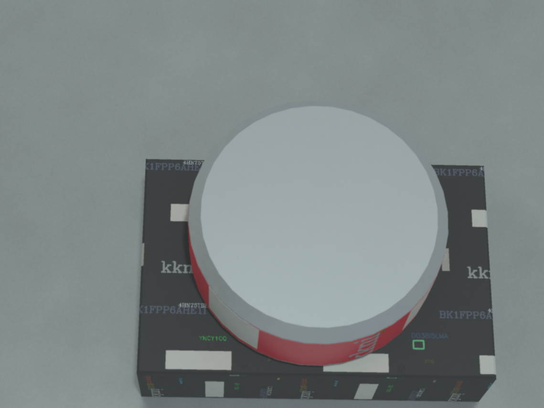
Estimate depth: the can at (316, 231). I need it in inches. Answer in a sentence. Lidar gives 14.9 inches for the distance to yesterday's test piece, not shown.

The can at (316, 231) sits about 17.1 inches away.

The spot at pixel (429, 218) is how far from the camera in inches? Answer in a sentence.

I'd say 17.2 inches.

